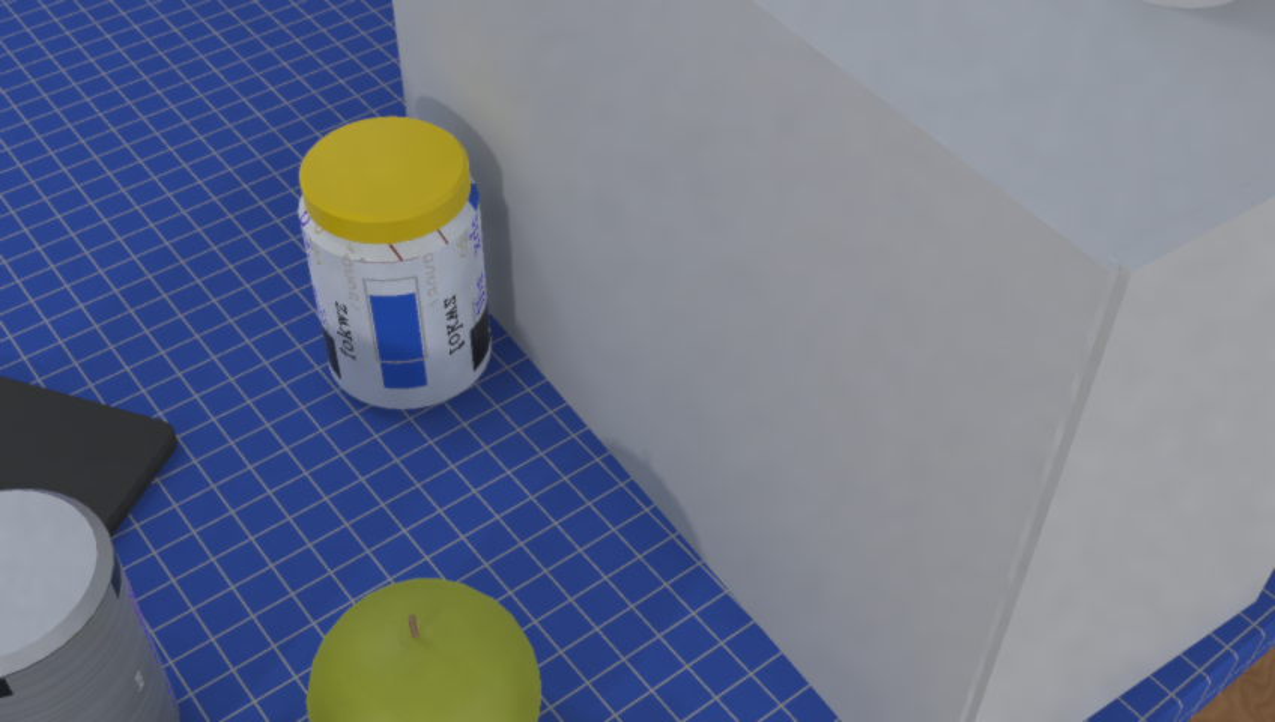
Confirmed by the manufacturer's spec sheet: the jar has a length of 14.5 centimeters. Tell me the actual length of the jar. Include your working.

Real span ~ 14.5 cm (as stated)
There's nothing to calculate: the length is 14.5 cm.
